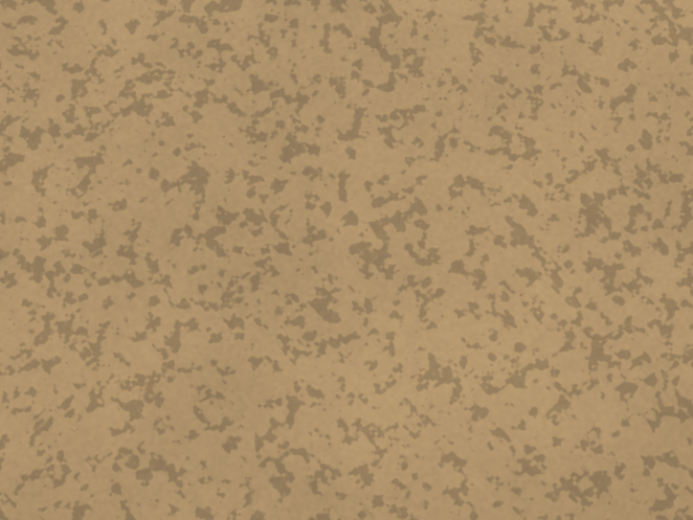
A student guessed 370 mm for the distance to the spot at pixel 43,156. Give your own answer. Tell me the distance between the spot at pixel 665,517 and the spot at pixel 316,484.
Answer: Around 45 mm.
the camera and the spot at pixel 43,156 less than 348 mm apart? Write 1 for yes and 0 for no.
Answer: 1
